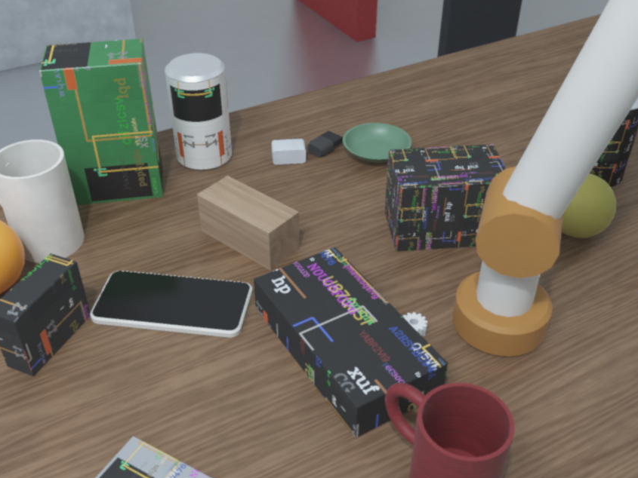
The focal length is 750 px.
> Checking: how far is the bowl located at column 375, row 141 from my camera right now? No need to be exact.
93 centimetres
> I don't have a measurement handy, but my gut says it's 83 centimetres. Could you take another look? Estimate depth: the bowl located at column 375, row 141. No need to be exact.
93 centimetres
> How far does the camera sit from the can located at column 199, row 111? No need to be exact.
84 centimetres
